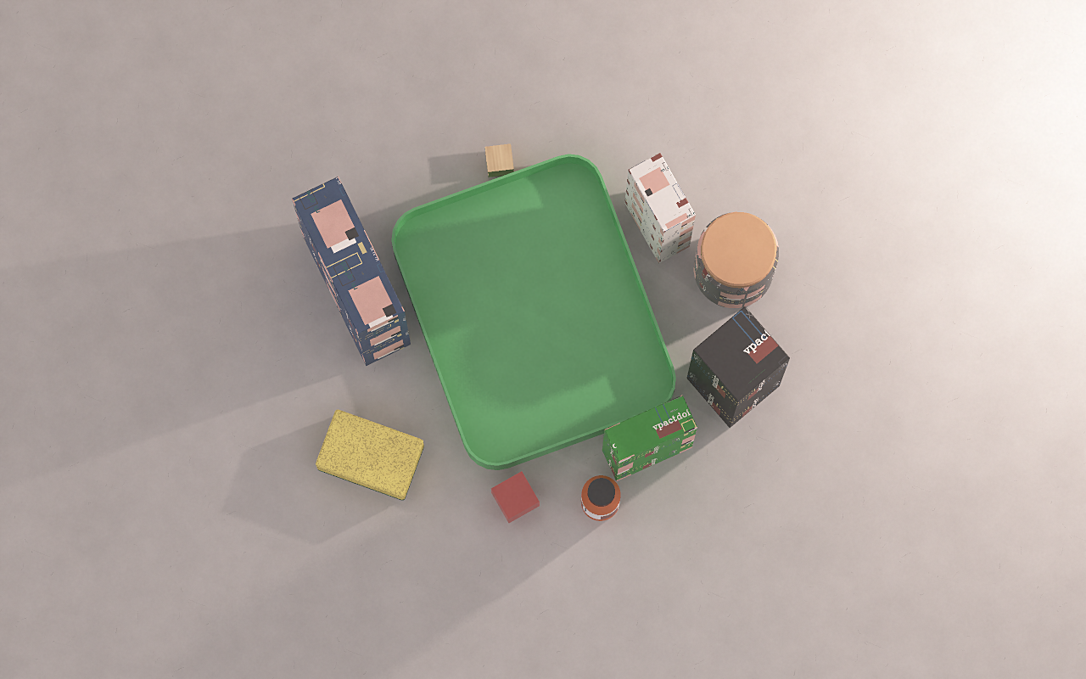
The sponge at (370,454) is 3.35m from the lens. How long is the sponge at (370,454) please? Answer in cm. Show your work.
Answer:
Depth = 335.0 cm (as stated)
Edge pixels: (325, 438), (414, 470)
Apparent size = √((414 - 325)² + (470 - 438)²) = 95 px
Focal length ≈ 4170 px
Real size = depth × apparent size / focal length = 335.0 × 95 / 4170 = 7.6 cm
